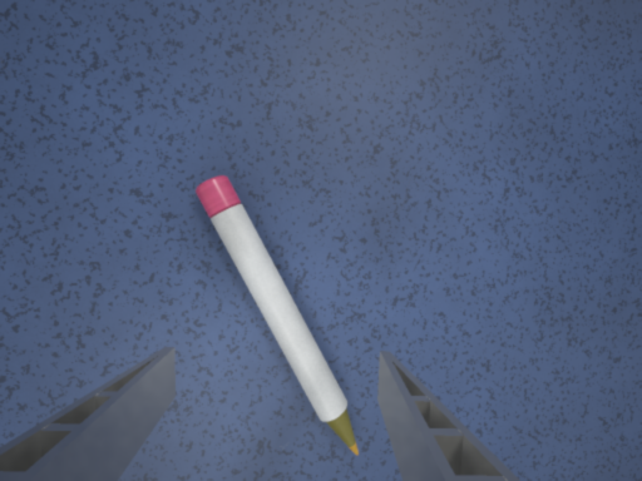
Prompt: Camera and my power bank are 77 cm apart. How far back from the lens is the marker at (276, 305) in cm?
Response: 14.2

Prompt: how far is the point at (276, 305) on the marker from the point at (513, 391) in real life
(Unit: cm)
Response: 14.1

